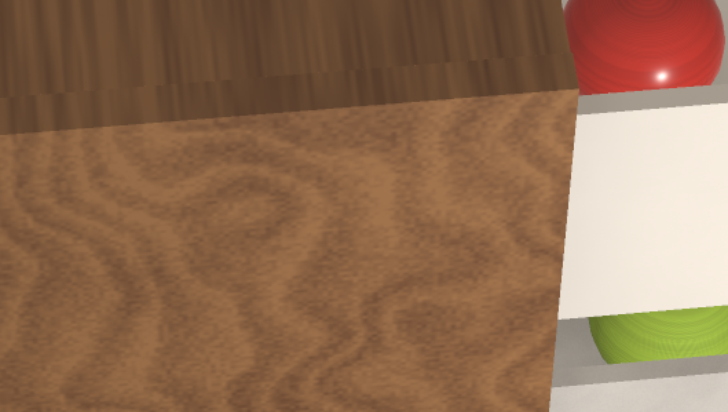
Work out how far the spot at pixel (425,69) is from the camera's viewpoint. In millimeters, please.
1065
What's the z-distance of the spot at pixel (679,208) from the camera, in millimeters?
1161
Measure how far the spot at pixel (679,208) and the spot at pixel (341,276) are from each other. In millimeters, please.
123
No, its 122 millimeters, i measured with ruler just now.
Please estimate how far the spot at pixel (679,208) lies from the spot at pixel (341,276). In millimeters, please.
122
